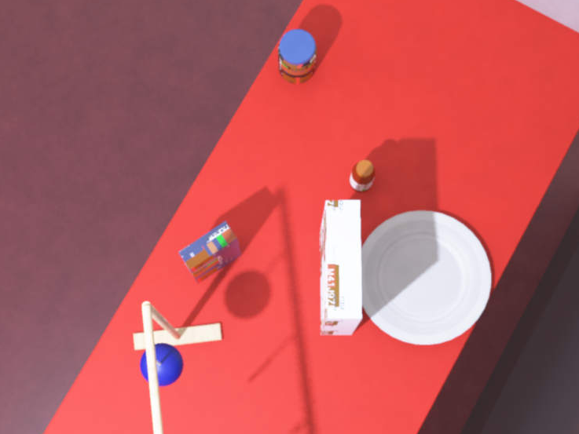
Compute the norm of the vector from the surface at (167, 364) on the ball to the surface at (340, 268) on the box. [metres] 0.32 m.
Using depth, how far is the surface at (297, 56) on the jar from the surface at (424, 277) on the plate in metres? 0.47 m.
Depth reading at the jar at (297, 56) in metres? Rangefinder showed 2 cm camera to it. I think there's been a mix-up: it looks like 1.99 m, not 2 cm.
